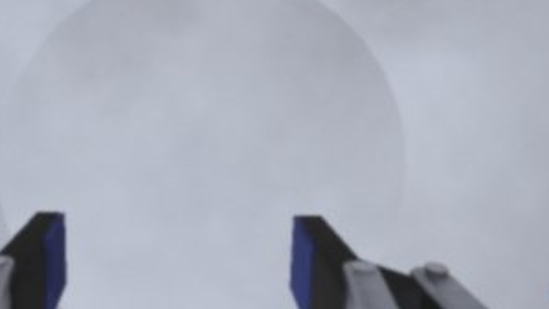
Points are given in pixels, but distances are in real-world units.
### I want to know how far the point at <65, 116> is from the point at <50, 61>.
Looks like 20 millimeters.

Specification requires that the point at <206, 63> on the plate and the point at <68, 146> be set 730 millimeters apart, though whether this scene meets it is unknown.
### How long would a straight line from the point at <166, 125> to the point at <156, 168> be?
It's about 16 millimeters.

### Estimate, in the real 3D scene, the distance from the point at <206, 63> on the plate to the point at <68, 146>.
Looks like 57 millimeters.

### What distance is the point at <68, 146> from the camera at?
Somewhere near 180 millimeters.

